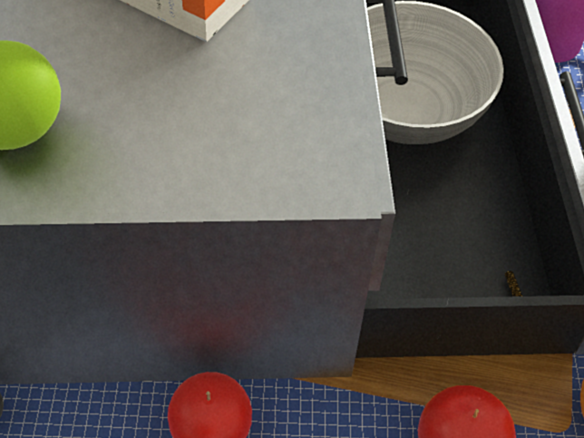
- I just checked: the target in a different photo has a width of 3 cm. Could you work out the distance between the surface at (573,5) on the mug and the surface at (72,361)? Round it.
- 60 cm
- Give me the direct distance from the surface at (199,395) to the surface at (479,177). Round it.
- 36 cm
